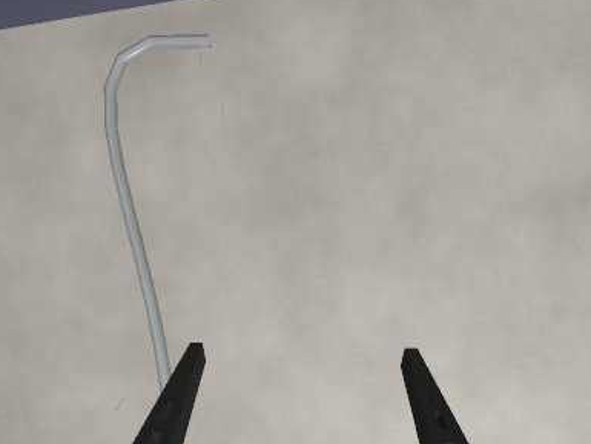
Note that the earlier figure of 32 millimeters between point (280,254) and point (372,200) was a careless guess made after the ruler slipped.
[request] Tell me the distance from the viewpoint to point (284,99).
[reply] Close to 178 millimeters.
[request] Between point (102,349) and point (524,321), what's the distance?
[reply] I'd say 192 millimeters.
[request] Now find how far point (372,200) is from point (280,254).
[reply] It comes to 49 millimeters.
